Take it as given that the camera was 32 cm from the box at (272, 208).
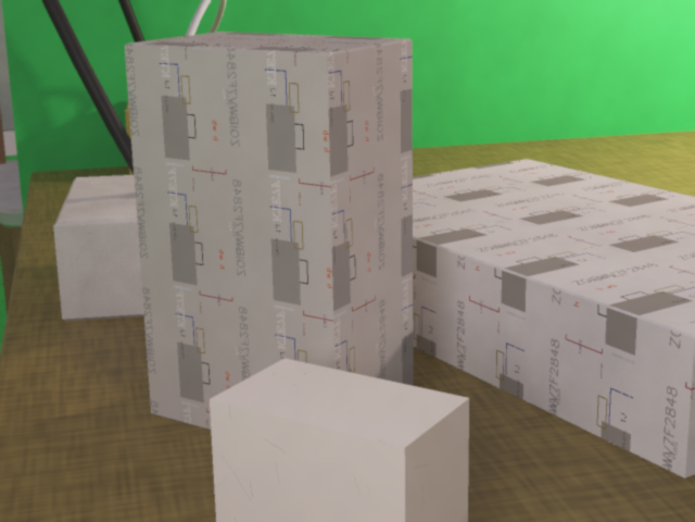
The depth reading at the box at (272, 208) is 32 cm.
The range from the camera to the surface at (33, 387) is 39 cm.
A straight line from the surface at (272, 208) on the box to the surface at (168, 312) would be 6 cm long.
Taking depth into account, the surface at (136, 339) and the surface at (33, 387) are 5 cm apart.
